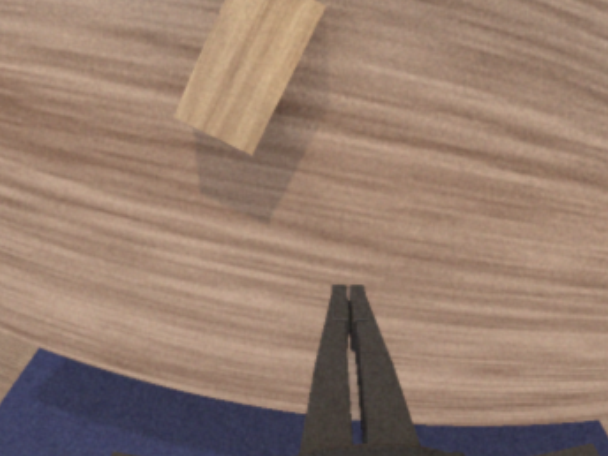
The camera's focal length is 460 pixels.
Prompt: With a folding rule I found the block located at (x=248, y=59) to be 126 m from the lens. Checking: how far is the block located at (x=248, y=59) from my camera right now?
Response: It looks closer to 126 millimeters, so I'd double-check that 126 m.

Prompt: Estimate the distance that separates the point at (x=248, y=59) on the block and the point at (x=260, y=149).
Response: 39 millimeters

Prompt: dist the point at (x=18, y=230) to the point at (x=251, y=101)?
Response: 129 millimeters

